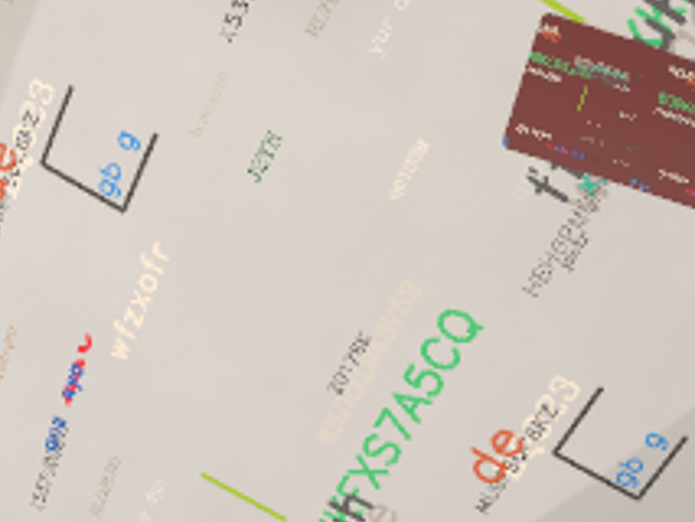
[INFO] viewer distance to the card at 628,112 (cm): 32.7
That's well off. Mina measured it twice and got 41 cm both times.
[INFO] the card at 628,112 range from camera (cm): 41
